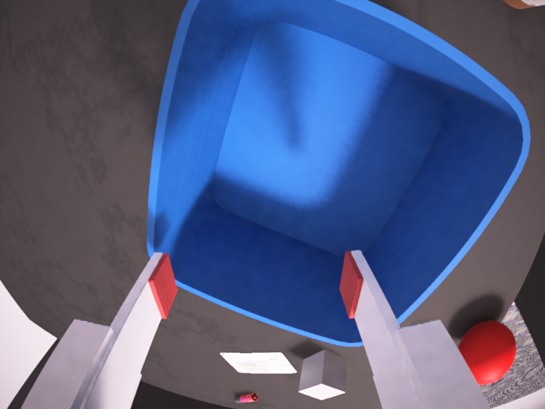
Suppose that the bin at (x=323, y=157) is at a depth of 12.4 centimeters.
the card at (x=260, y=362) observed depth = 23.7 centimeters.
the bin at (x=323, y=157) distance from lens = 12.4 centimeters.
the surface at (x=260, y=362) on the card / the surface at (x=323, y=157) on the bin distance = 22.4 centimeters.
